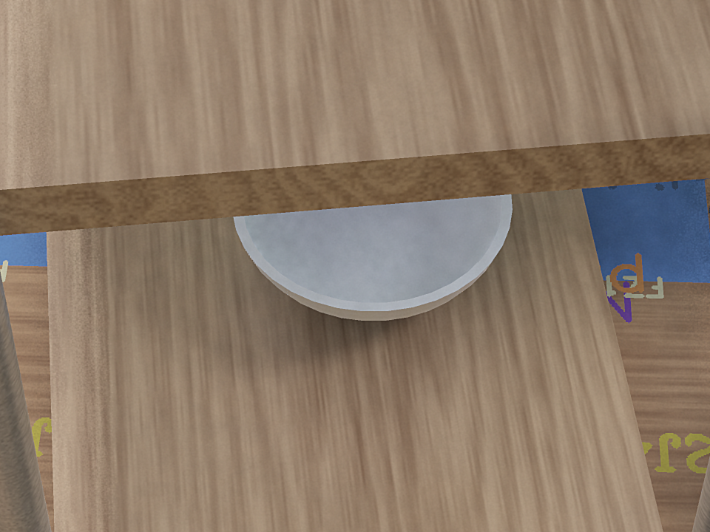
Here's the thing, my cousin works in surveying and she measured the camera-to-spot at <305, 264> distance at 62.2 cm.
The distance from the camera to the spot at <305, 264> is 62.2 cm.
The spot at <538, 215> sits 64 cm from the camera.
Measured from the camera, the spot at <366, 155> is 38.8 cm away.
